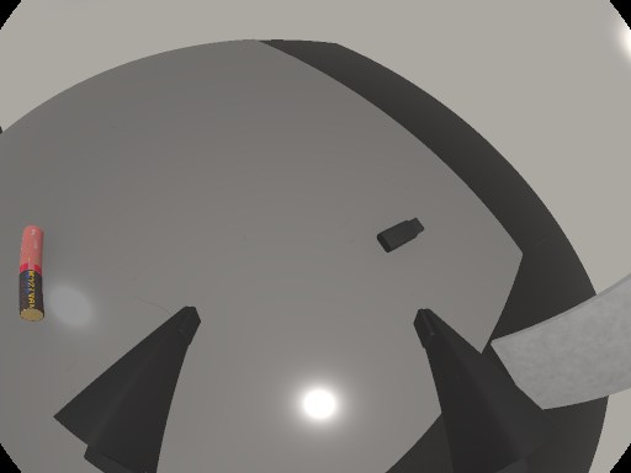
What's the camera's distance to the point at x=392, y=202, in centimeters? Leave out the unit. 19.2
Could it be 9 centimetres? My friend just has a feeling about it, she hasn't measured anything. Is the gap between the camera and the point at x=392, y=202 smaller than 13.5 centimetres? no
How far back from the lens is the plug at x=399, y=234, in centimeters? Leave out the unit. 16.4
